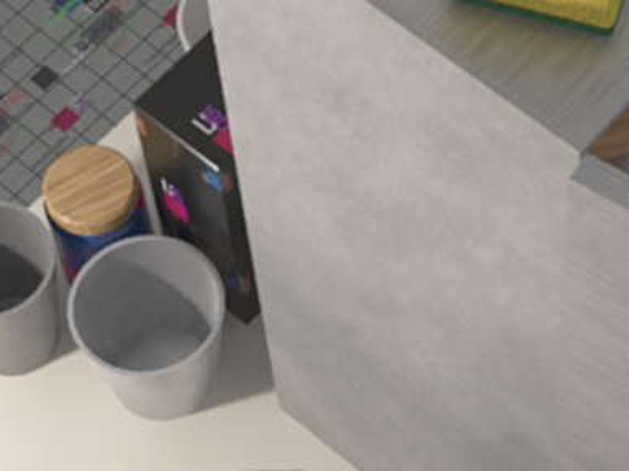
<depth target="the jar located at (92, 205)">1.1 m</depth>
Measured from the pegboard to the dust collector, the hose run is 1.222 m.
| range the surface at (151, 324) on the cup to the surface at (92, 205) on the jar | 0.078 m |
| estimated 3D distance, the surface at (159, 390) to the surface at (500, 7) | 0.39 m |
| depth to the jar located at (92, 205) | 1.1 m |
